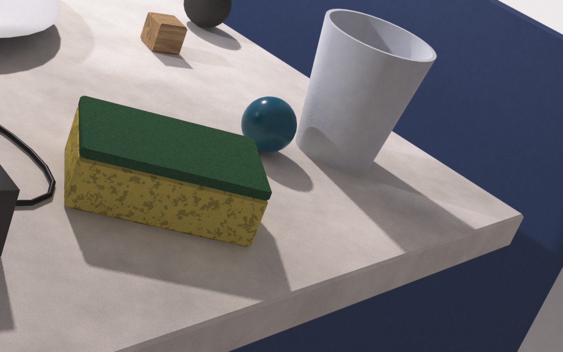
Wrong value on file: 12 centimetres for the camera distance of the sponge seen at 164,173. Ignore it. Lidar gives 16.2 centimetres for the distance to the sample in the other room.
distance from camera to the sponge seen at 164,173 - 61.1 centimetres.
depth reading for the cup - 76.2 centimetres.
